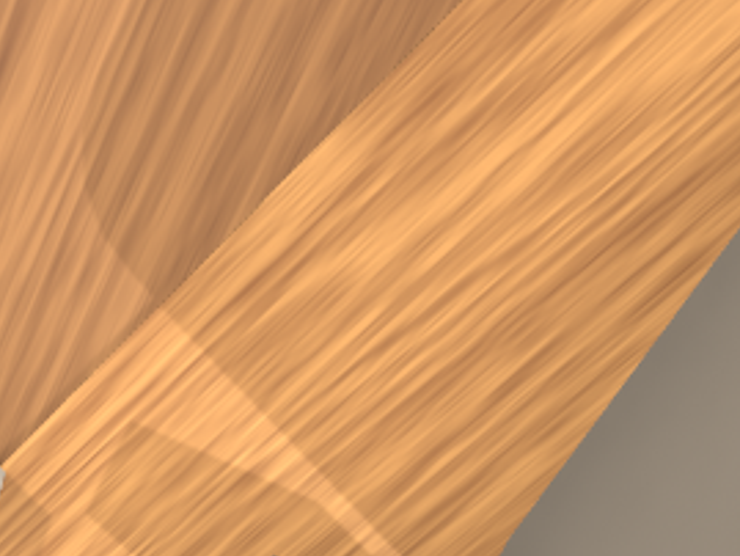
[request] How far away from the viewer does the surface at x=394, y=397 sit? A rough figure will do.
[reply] Maybe 10 inches.
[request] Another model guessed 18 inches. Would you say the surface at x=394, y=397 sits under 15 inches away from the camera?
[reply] yes
